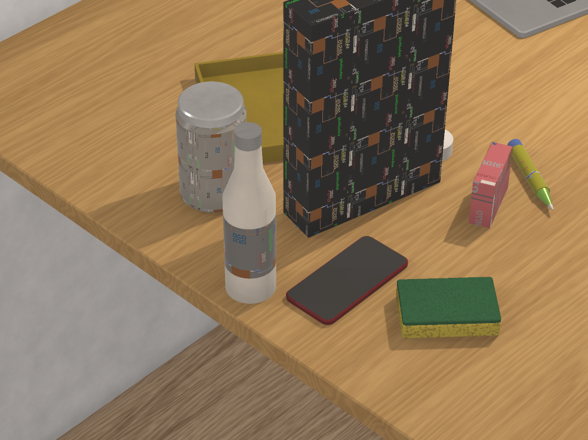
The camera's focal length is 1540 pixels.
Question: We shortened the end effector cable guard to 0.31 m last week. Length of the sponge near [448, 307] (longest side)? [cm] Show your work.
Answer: Distance from the camera ≈ 175.1 cm
Opposite edges: (397, 308), (497, 306)
Apparent size = √((497 − 397)² + (308 − 306)²) = 100 px
Physical size = distance from the camera × apparent size / focal length = 175.1 × 100 / 1540 = 11.4 cm
